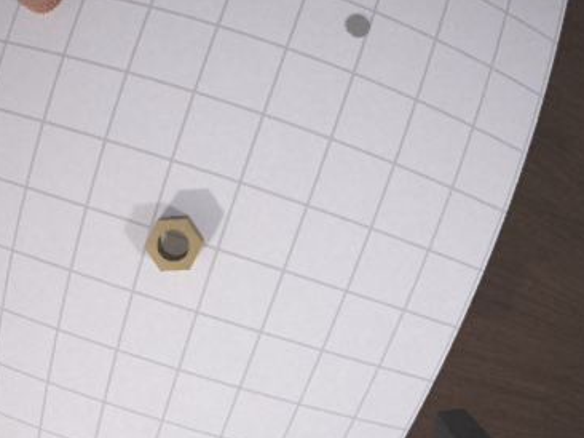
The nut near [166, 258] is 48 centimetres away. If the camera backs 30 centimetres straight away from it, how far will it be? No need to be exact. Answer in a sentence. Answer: That comes to 78 centimetres.
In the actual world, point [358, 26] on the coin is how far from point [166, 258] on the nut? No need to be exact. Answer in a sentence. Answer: Going straight from point [358, 26] on the coin to point [166, 258] on the nut covers 31 centimetres.
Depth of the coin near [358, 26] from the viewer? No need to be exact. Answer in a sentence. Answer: The coin near [358, 26] is at a depth of 48 centimetres.
